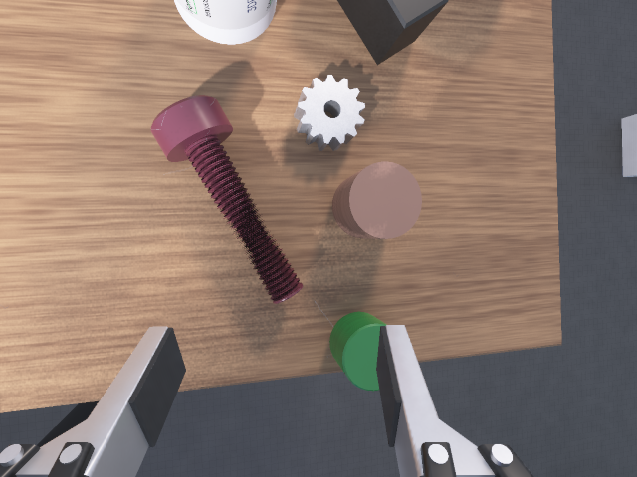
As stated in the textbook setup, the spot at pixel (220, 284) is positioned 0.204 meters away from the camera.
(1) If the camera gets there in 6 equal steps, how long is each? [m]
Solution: 0.034
